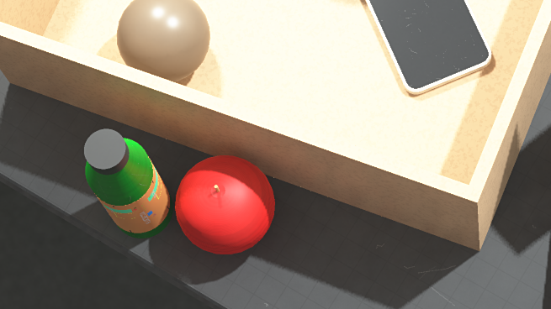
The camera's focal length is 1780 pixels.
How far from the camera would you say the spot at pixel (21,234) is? 2.35 m
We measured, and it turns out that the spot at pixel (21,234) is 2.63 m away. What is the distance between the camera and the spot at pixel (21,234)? 2.63 m
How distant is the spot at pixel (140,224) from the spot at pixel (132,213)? 0.03 m
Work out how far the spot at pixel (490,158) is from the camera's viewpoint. 1.38 m
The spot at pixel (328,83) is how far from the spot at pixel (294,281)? 0.18 m
